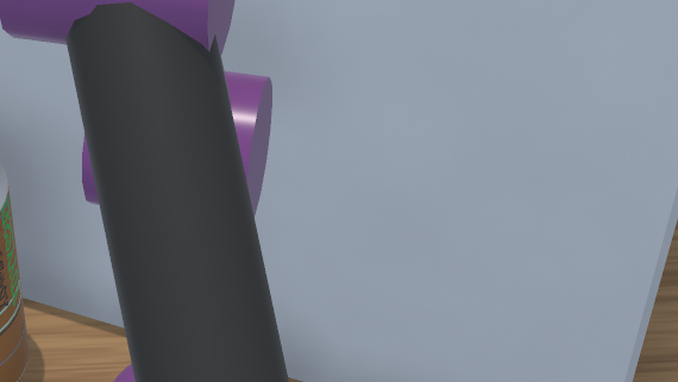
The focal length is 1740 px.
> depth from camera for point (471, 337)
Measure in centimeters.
~77 centimeters
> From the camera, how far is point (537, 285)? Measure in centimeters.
~73 centimeters
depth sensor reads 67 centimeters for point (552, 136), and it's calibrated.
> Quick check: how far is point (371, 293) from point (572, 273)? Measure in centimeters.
~9 centimeters
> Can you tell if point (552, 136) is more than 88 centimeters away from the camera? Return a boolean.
false
